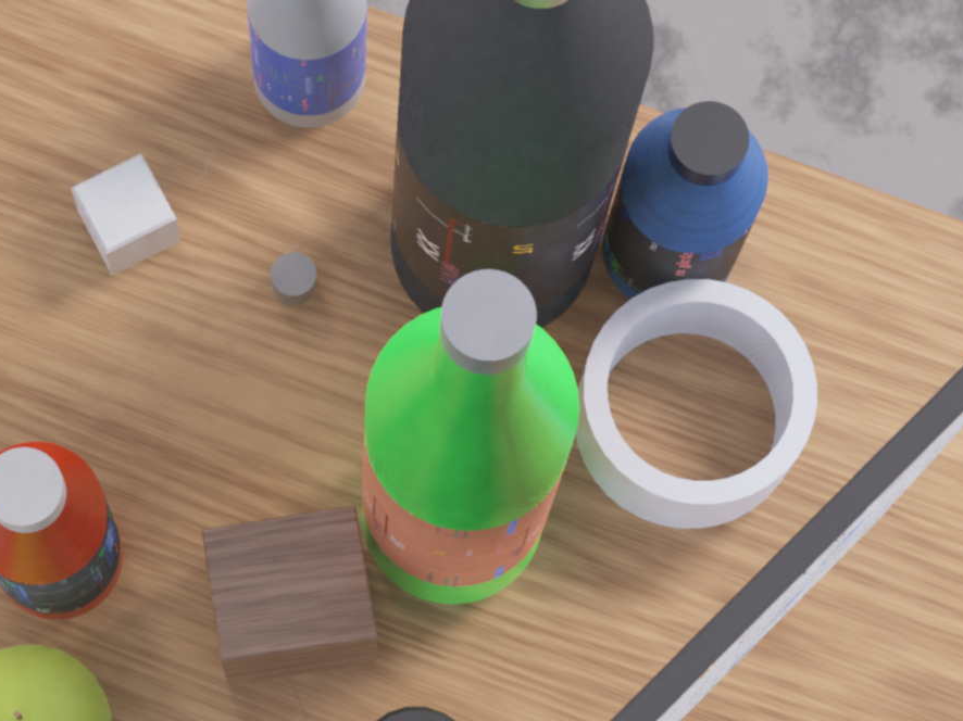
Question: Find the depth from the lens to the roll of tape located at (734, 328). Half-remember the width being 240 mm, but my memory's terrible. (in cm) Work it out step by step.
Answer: True span ≈ 9.4 cm
Opposite edges: (586, 365), (805, 444)
Span in pixels = √((805 - 586)² + (444 - 365)²) = 233 px
Focal length ≈ 2750 px
Depth = focal length · true span / span in pixels = 2750 · 9.4 / 233 = 110.9 cm
